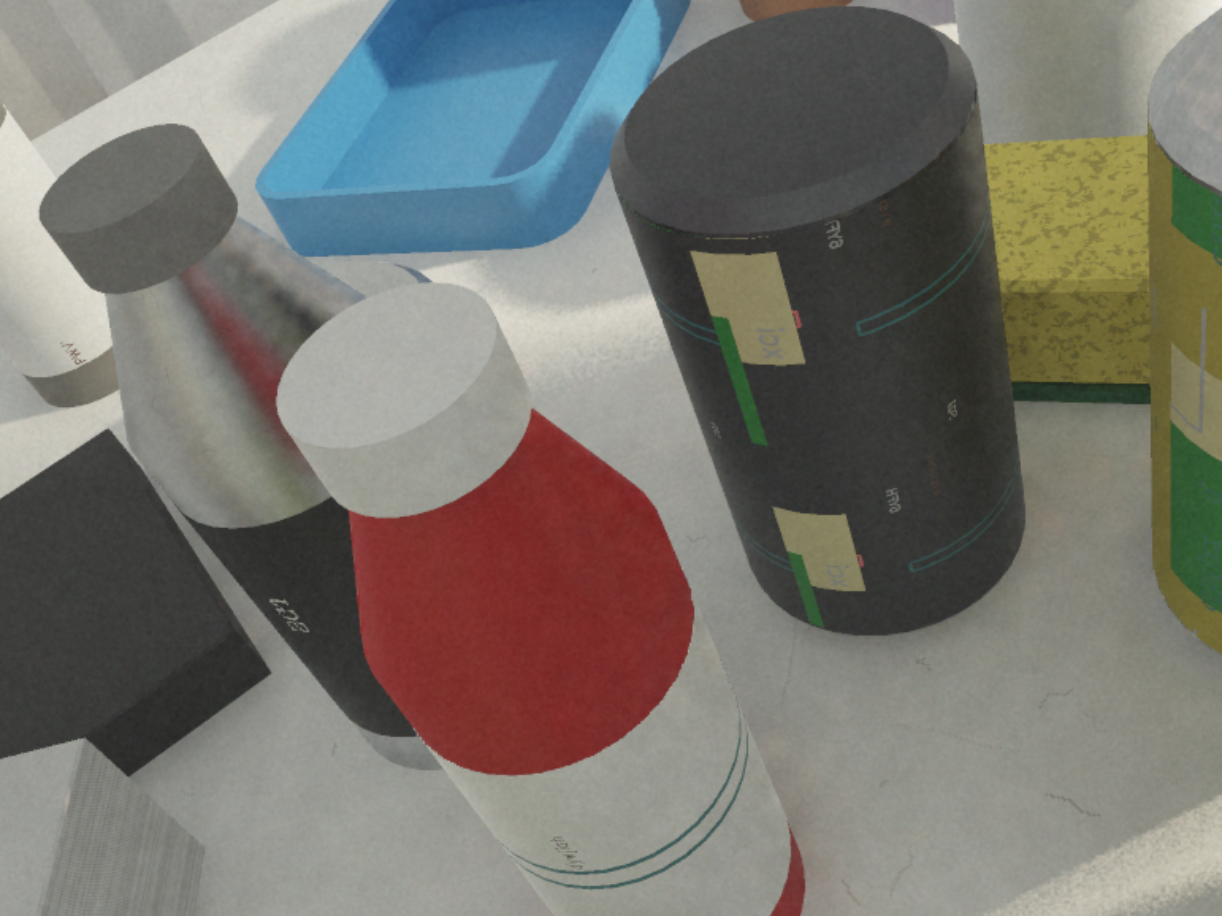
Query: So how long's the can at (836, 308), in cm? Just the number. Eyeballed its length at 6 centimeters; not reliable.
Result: 13
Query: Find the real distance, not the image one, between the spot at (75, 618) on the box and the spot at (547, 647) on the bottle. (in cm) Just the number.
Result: 22
